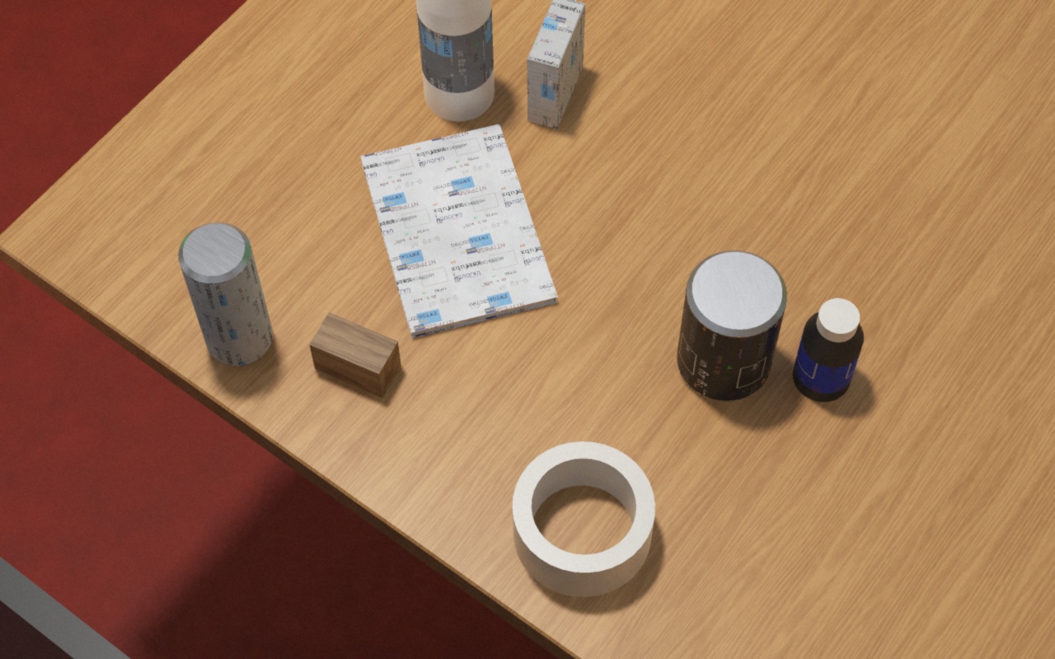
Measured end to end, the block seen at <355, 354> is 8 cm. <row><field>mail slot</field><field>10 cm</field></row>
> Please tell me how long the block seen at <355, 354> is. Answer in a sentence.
It's 8 cm.
